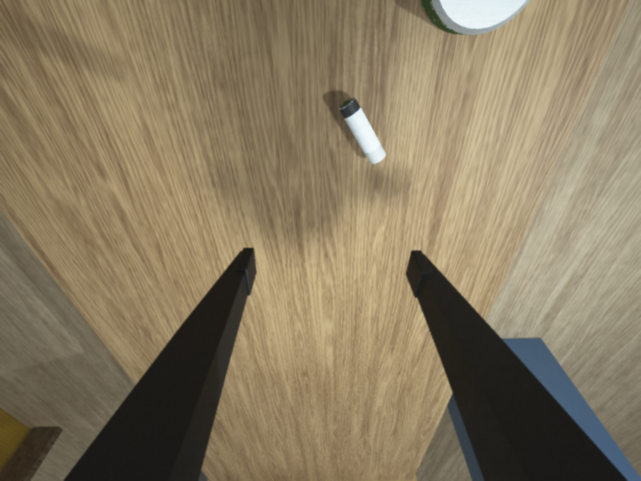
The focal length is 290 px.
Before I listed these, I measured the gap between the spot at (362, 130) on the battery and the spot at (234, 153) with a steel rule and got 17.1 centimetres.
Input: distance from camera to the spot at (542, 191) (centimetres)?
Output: 42.6
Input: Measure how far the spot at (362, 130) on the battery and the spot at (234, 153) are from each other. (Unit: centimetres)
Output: 17.1
